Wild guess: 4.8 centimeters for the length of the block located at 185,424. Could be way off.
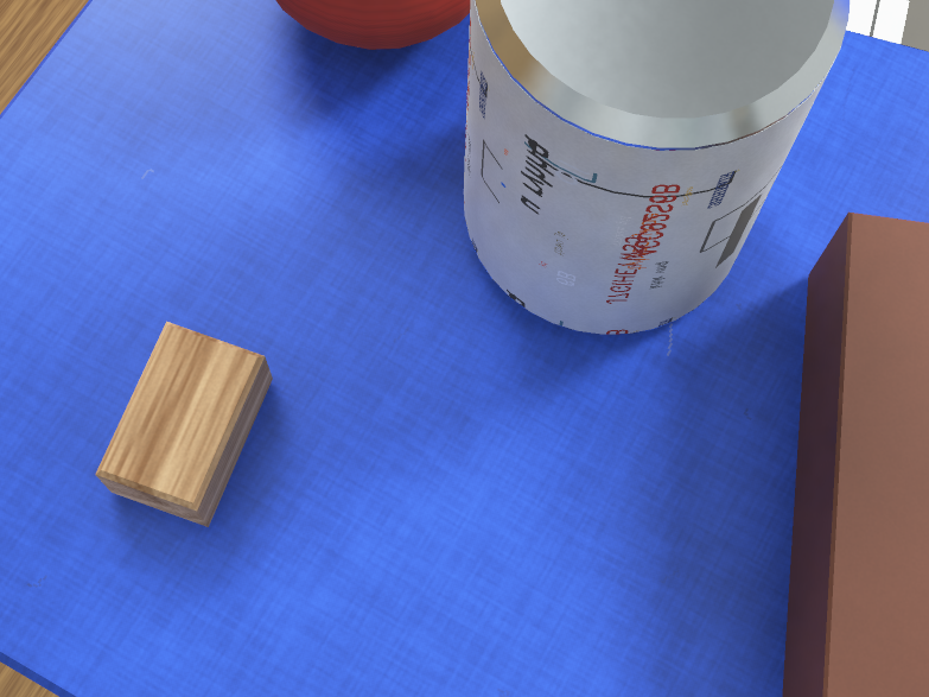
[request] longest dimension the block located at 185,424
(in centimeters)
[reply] 4.1 centimeters
